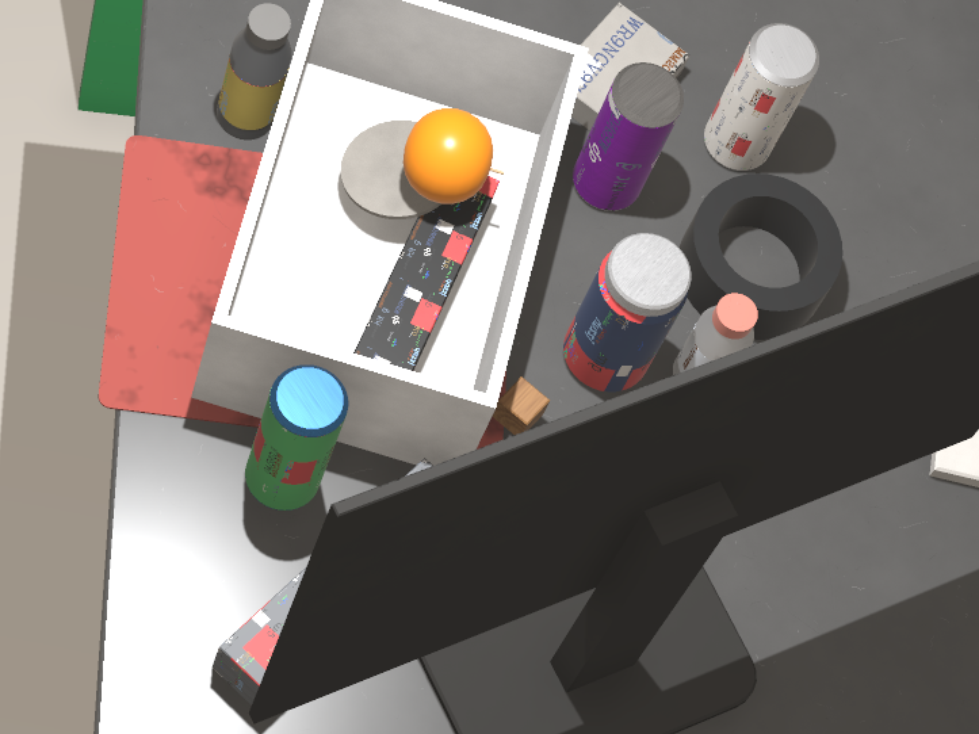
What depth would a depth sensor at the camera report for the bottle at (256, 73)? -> about 2.26 meters
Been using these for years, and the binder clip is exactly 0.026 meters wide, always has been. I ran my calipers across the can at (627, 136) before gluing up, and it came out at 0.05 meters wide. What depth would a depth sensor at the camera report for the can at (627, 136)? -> about 2.2 meters
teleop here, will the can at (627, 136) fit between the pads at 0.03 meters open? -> nope
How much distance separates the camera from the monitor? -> about 1.91 meters
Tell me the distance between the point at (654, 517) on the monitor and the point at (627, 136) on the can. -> about 0.4 meters
